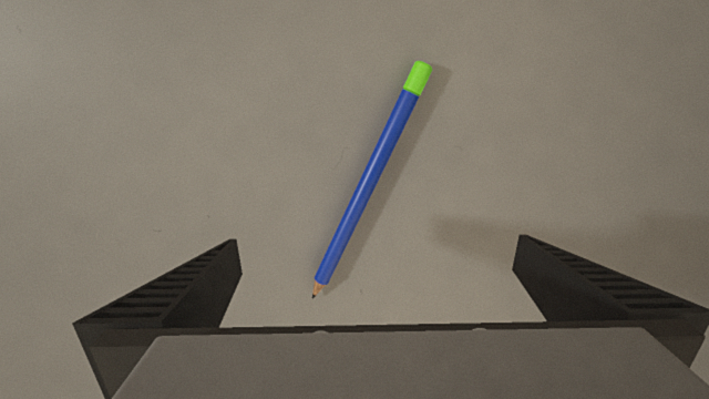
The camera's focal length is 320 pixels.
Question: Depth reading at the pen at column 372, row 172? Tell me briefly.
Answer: 16.7 centimetres, roughly.

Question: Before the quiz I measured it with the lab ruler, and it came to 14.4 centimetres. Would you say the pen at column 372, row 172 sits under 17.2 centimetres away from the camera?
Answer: yes

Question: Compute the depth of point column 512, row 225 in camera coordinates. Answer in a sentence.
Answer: The depth is 16.7 centimetres.

